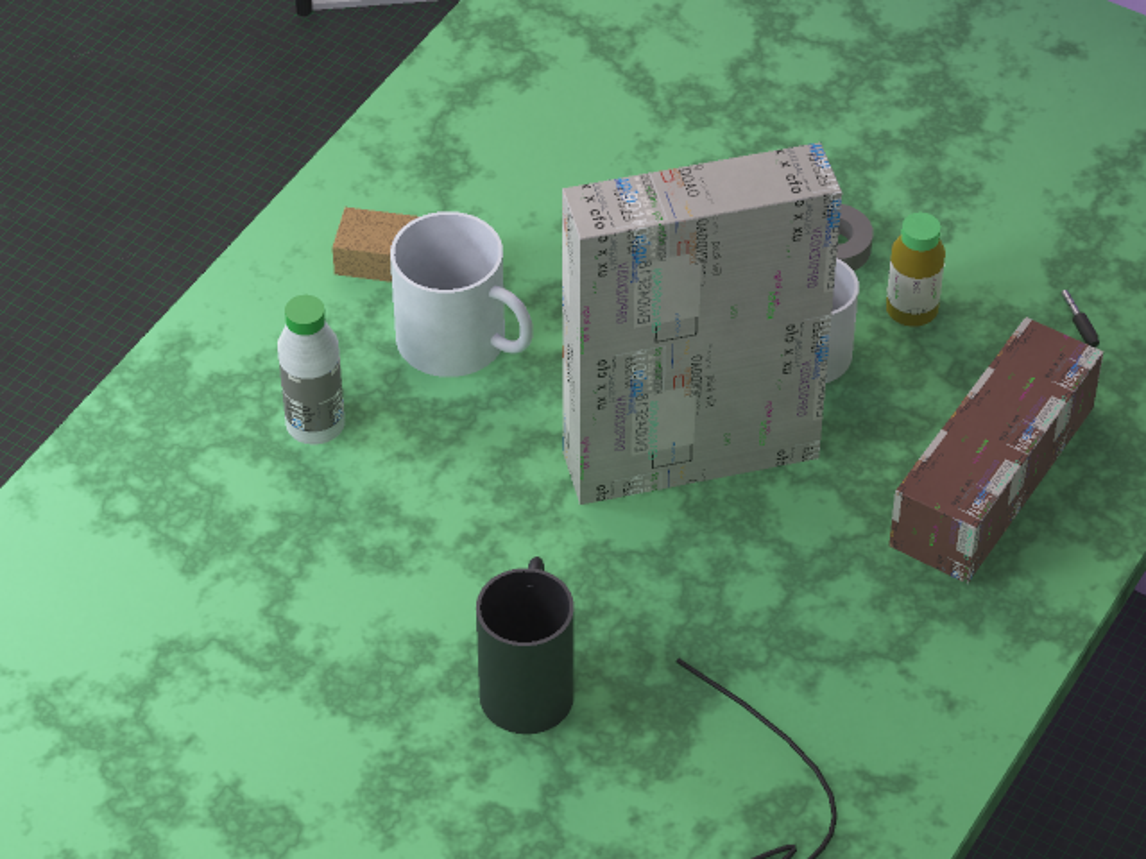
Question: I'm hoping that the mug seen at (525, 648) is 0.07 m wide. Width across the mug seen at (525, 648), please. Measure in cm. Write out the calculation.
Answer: Depth ≈ 227.8 cm
Opposite edges: (478, 645), (573, 645)
Apparent size = 573 − 478 = 95 px
Focal length ≈ 3220 px
True size = depth × apparent size ÷ focal length = 227.8 × 95 ÷ 3220 = 6.7 cm
